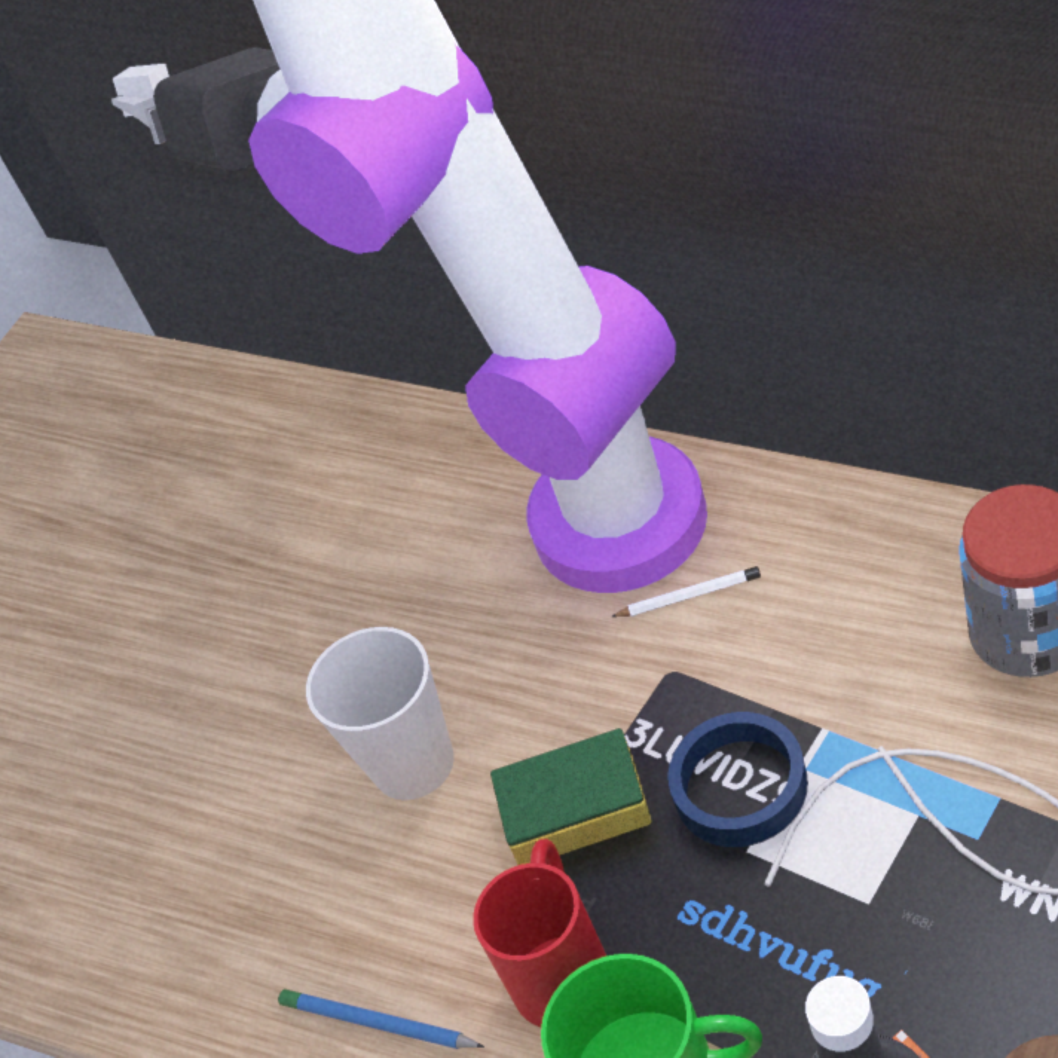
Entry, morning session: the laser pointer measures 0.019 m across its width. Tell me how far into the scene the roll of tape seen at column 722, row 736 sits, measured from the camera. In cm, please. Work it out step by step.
True span ≈ 9.3 cm
Opposite edges: (673, 801), (803, 757)
Span in pixels = √((803 − 673)² + (801 − 757)²) = 137 px
Focal length ≈ 1940 px
Depth = focal length × true span / span in pixels = 1940 × 9.3 / 137 = 131.7 cm
